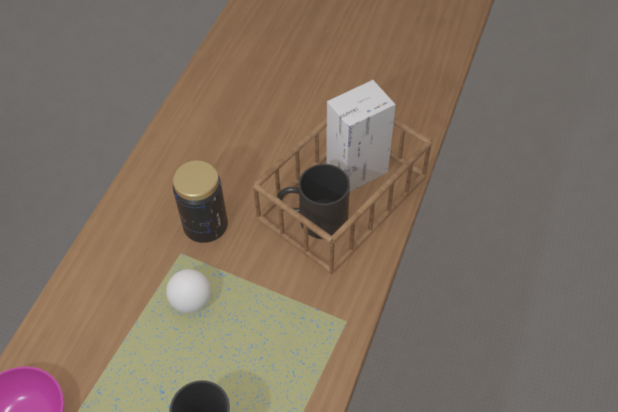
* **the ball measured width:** 64 mm
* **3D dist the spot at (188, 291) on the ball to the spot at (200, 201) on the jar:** 137 mm
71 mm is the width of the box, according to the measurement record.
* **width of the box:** 71 mm
